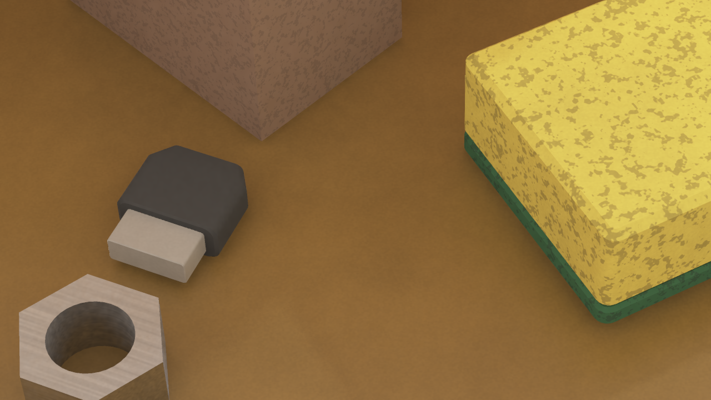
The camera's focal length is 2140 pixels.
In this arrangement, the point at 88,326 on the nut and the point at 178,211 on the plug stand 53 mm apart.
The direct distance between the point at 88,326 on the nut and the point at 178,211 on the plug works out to 53 mm.
